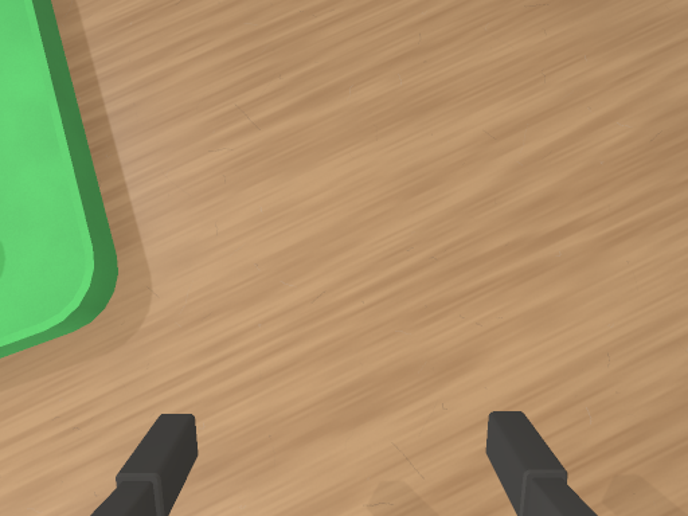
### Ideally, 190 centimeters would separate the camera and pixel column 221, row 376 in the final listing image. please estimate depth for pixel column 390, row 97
18.3 centimeters.

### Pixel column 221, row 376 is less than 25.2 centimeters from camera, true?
Yep.

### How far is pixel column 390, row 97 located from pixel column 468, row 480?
15.3 centimeters.

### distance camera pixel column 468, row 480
15.3 centimeters.

